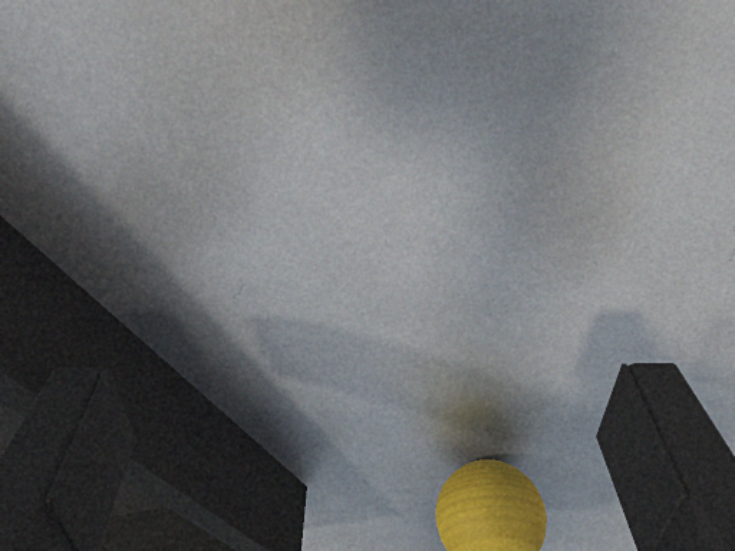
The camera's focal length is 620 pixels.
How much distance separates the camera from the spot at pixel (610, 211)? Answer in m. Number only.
0.098
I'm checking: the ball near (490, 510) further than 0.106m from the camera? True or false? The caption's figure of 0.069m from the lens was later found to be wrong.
true
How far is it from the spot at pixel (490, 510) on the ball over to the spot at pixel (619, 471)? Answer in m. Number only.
0.053
